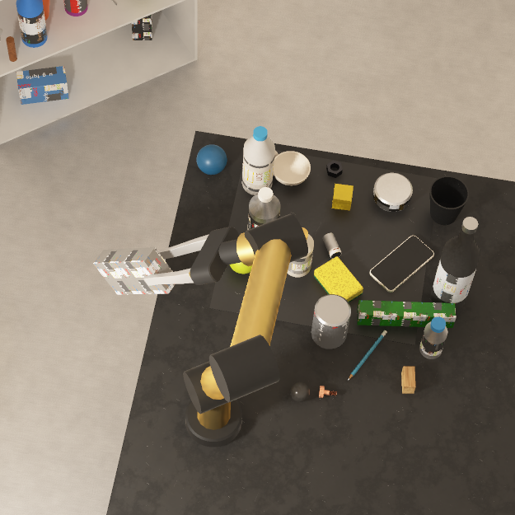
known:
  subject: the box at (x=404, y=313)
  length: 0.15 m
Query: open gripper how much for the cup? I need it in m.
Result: 0.06 m.
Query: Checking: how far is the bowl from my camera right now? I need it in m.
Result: 2.41 m.
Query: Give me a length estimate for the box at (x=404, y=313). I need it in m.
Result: 0.15 m.
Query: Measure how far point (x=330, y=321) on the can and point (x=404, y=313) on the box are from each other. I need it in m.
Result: 0.13 m.
